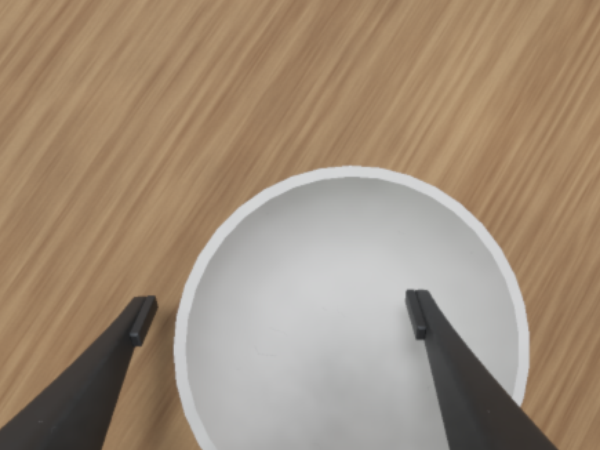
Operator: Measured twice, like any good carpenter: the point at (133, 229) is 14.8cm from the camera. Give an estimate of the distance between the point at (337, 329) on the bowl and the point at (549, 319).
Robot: 7.3cm.
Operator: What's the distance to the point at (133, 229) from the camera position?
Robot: 14.8cm.
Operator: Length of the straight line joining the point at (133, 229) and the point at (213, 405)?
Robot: 6.1cm.
